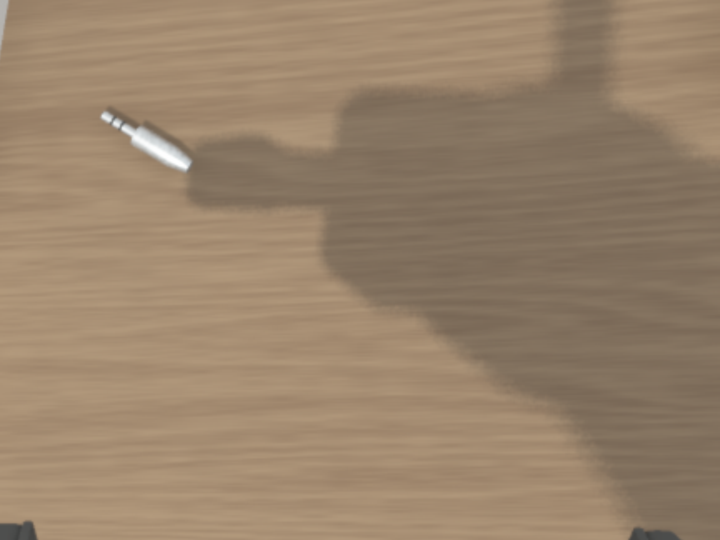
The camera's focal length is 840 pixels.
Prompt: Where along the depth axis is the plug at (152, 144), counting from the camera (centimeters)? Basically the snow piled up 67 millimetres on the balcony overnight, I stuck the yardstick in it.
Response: The plug at (152, 144) sits 27.9 centimetres from the camera.

